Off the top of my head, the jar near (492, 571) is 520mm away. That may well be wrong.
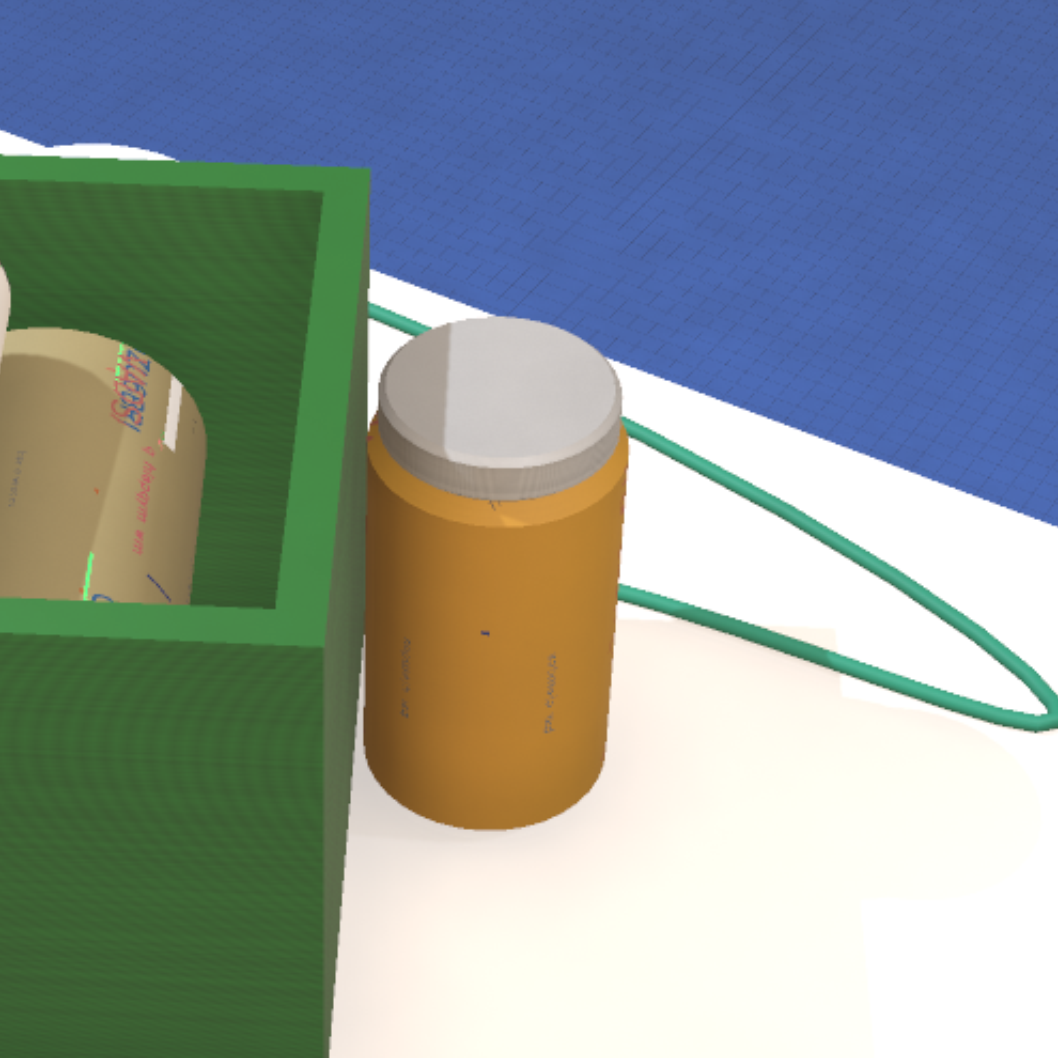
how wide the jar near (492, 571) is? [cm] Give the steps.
Depth ≈ 87.3 cm
Edges: (367, 572), (619, 575)
Size in pixels = √((619 - 367)² + (575 - 572)²) = 252 px
Focal length ≈ 3130 px
Physical size = depth × size in pixels / focal length = 87.3 × 252 / 3130 = 7.0 cm
